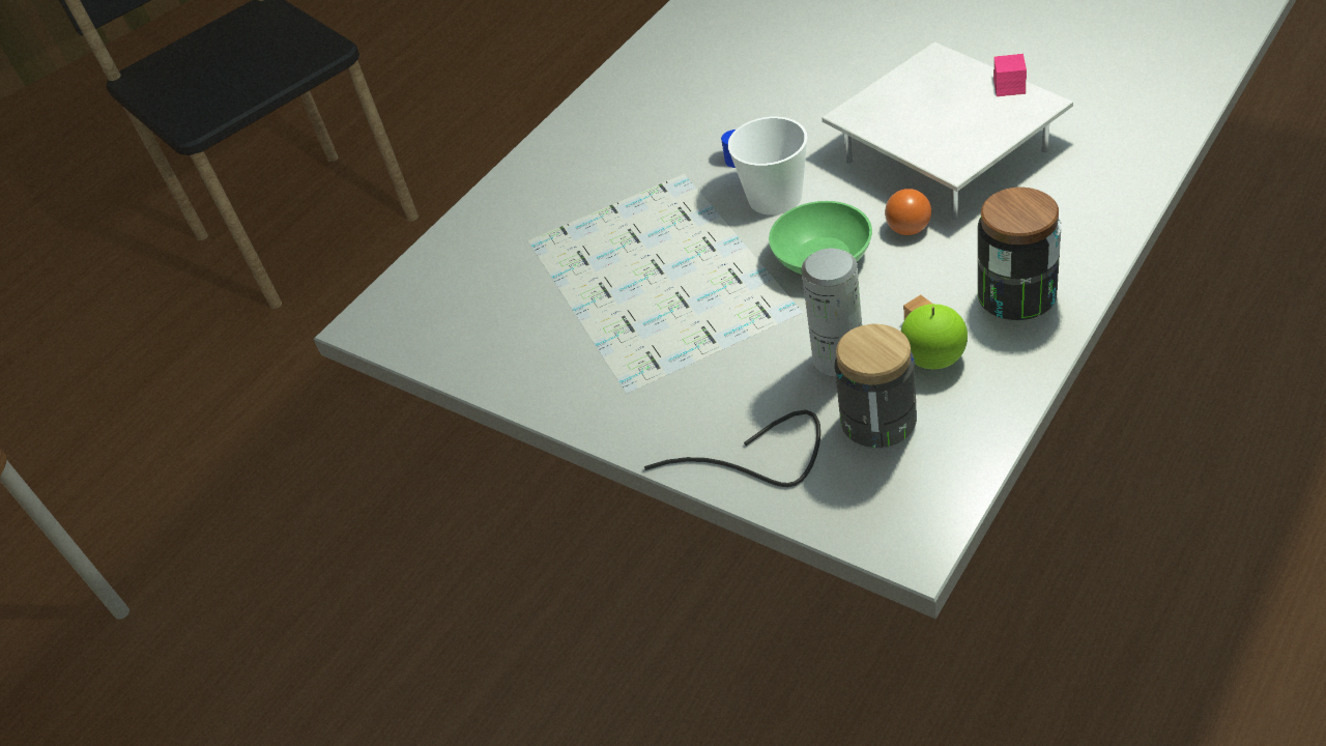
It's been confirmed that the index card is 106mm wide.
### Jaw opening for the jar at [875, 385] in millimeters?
Just about 71 millimetres.

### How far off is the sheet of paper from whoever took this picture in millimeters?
Roughly 1471 millimetres.

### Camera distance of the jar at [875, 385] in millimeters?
About 1191 millimetres.

